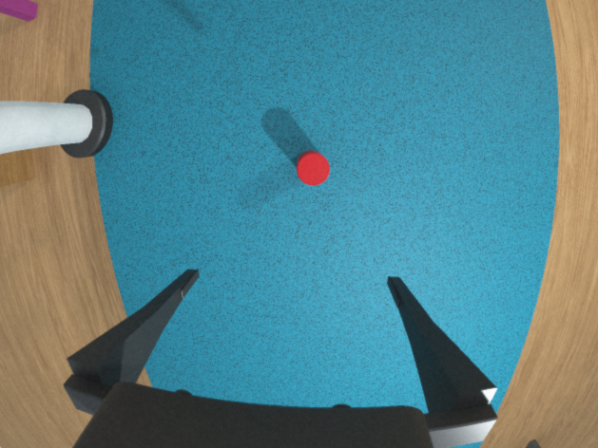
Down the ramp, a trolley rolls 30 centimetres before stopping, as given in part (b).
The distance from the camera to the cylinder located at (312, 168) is 29 centimetres.
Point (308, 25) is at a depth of 31 centimetres.
